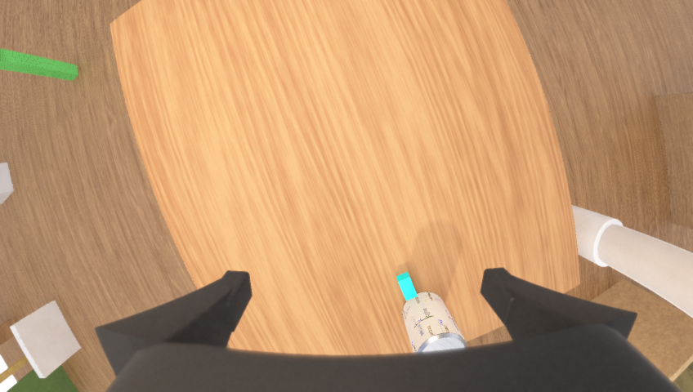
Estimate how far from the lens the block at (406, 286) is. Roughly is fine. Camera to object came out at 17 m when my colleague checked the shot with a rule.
About 17in, going by the photo. Is 17 m a typo?
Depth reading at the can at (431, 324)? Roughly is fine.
14in
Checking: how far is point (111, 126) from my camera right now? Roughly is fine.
48in
